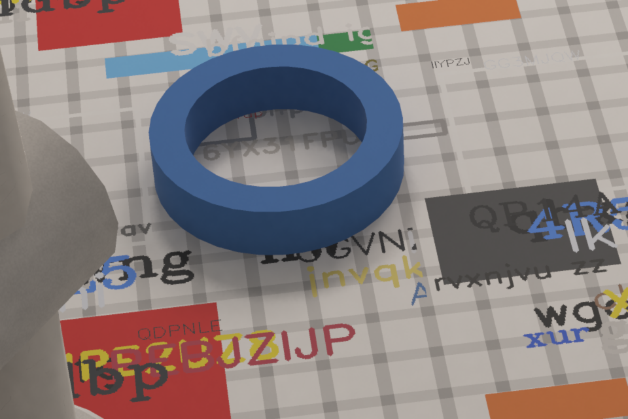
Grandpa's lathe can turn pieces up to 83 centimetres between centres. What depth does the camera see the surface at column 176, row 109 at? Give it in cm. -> Approximately 103.3 centimetres.
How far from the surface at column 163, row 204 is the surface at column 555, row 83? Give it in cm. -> Somewhere around 18.2 centimetres.
